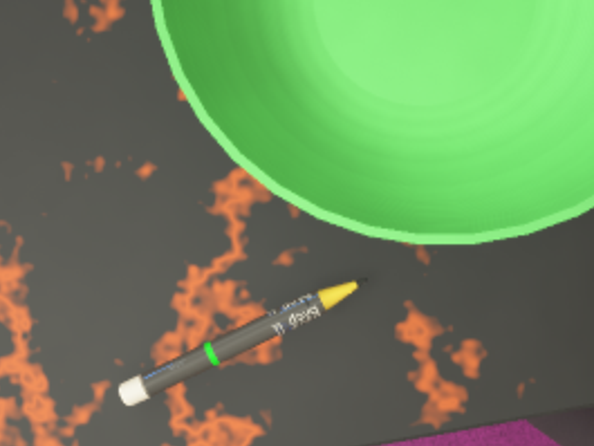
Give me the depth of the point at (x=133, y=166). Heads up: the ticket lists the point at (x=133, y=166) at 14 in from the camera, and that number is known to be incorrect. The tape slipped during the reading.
Around 10.4 in.
